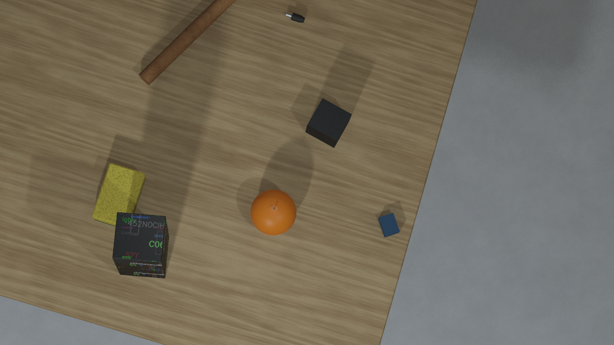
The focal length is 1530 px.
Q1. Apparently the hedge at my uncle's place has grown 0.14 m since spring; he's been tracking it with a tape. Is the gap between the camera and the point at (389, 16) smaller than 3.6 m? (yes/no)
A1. Yes

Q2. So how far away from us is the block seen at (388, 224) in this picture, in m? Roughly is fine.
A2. 2.5

